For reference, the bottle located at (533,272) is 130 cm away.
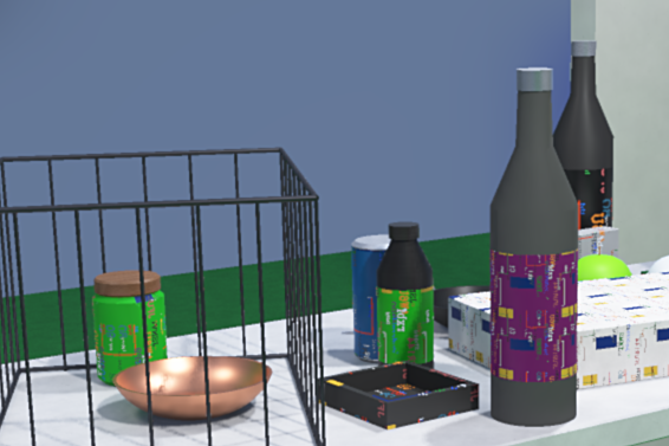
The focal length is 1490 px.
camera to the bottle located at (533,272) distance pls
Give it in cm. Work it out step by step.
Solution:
Depth = 130.0 cm (your figure)
No estimate is needed, so the answer is 130.0 cm.
